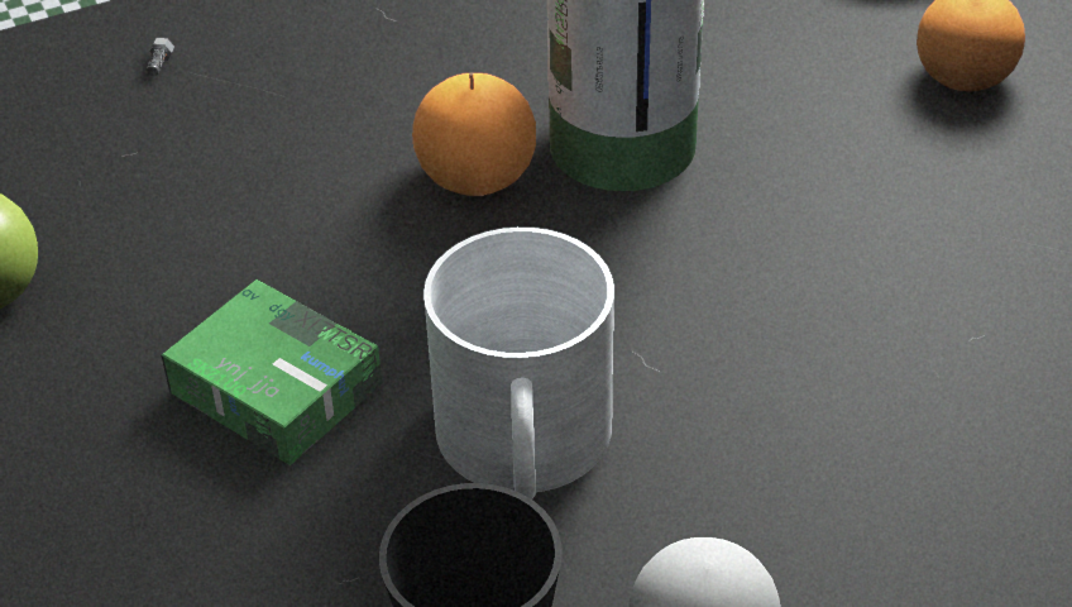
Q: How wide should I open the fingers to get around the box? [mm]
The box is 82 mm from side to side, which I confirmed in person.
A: 82
